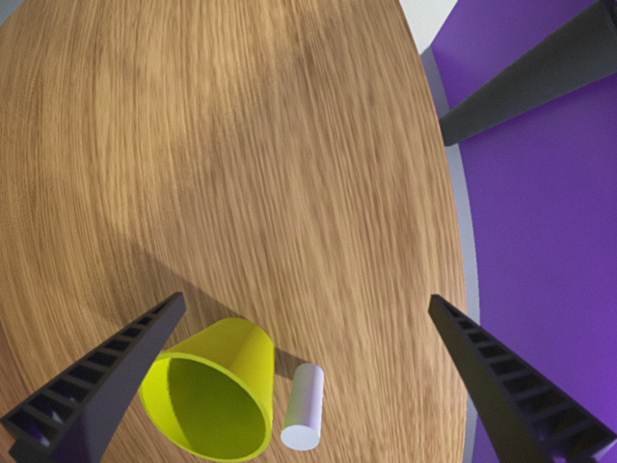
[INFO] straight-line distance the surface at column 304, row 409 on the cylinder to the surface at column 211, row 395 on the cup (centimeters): 7.8
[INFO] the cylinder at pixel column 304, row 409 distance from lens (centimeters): 15.2
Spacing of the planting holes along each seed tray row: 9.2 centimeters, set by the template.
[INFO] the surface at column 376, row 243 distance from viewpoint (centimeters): 19.5
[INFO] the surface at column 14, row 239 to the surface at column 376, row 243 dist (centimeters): 40.9
